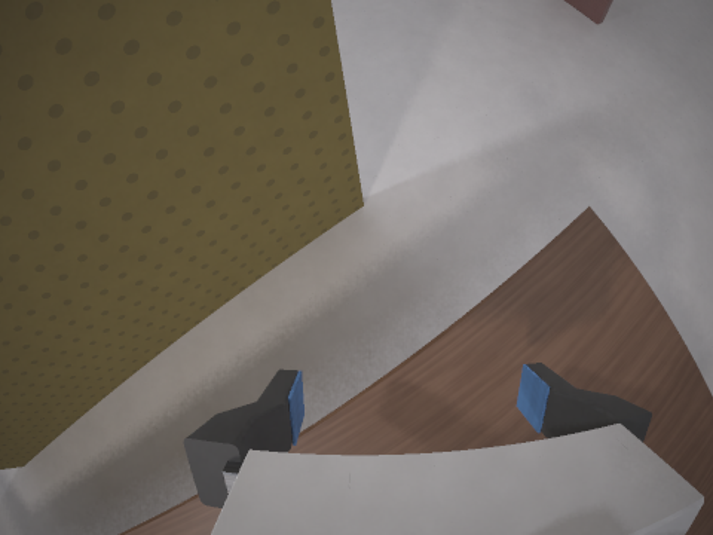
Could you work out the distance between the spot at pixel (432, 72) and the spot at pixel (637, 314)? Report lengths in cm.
104.8
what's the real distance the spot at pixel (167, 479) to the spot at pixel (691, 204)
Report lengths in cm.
178
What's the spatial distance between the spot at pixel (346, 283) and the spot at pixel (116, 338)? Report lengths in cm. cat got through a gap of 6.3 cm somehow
54
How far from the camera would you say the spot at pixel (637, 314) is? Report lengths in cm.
18.5
